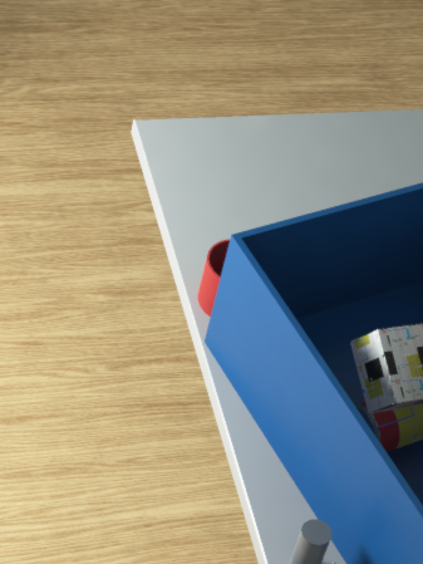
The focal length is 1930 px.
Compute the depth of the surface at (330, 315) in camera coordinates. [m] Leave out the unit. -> 2.79
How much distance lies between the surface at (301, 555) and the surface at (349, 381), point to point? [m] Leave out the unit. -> 0.35
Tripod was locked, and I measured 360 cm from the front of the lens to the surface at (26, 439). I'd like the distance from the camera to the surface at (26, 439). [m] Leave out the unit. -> 3.6
